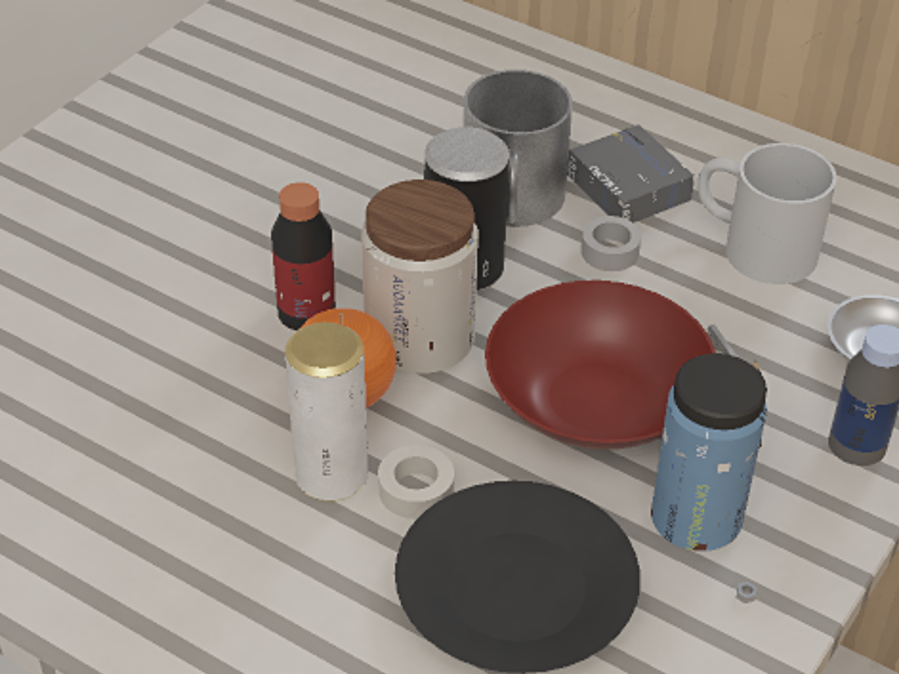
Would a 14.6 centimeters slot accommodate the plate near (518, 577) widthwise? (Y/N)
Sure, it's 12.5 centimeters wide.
Y
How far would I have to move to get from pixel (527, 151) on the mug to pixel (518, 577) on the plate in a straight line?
approx. 29.2 centimeters
